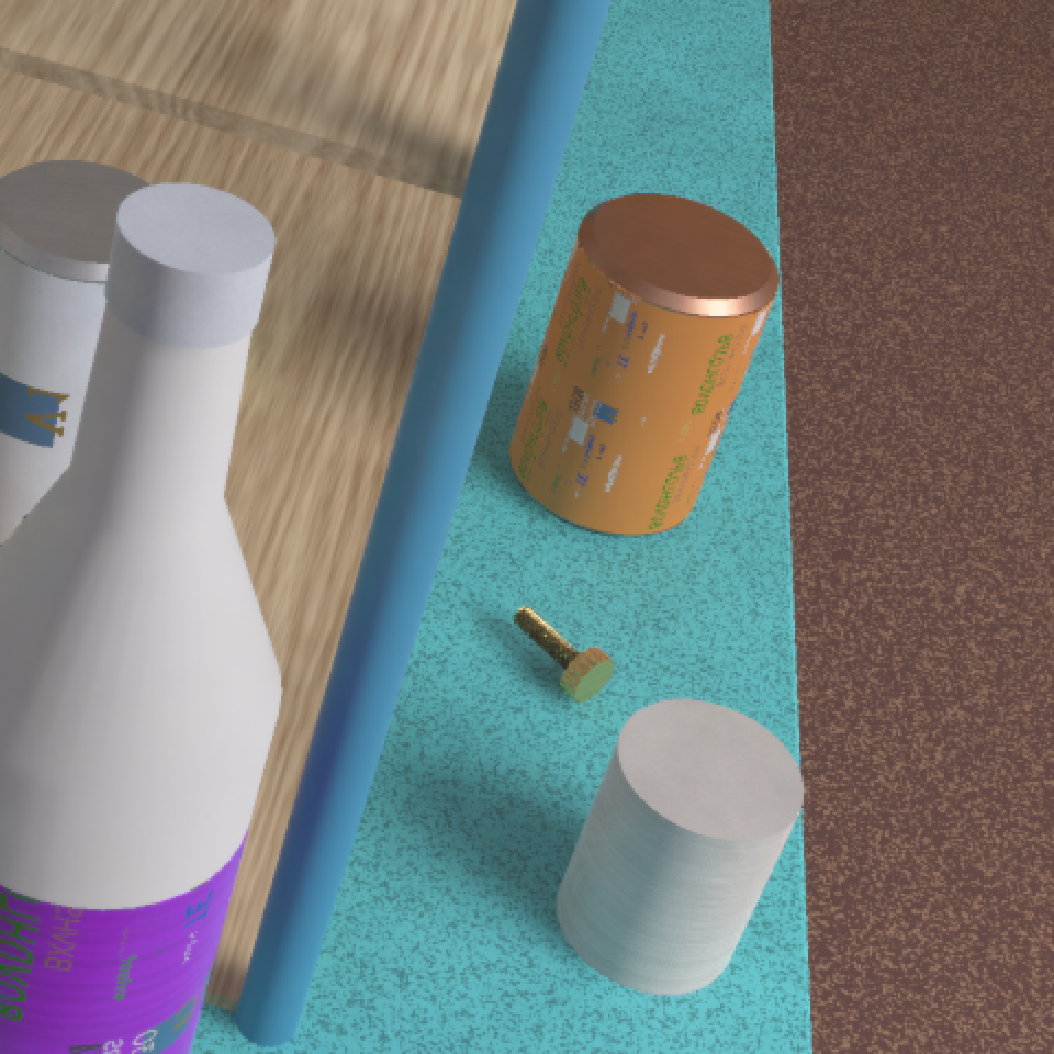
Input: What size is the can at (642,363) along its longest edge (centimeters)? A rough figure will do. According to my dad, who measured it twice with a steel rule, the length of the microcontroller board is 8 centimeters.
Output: Approximately 13 centimeters.
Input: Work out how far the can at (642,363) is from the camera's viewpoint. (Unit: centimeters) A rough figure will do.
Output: It's 84 centimeters away.
